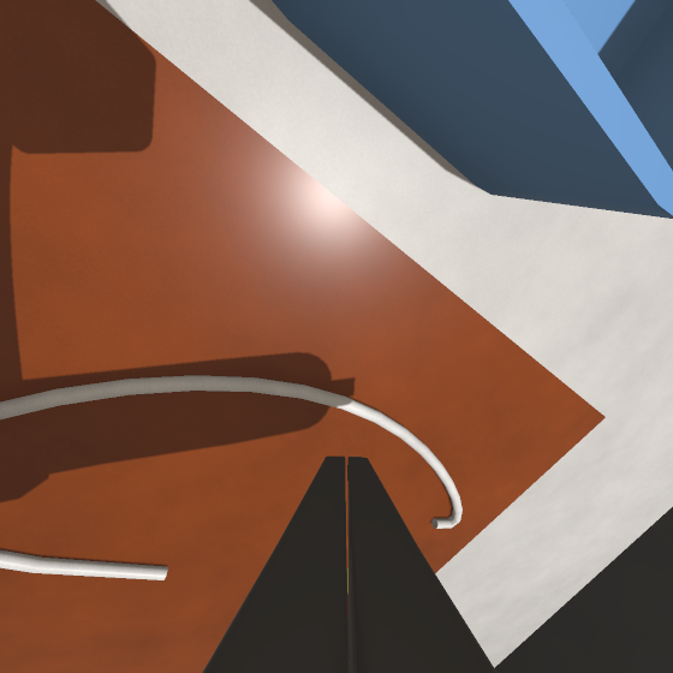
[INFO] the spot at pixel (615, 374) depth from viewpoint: 21.4 centimetres
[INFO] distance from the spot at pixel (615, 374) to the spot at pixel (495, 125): 20.8 centimetres
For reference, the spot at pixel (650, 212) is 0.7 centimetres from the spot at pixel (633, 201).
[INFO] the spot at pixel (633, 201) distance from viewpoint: 8.5 centimetres
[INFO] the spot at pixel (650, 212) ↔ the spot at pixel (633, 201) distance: 0.7 centimetres
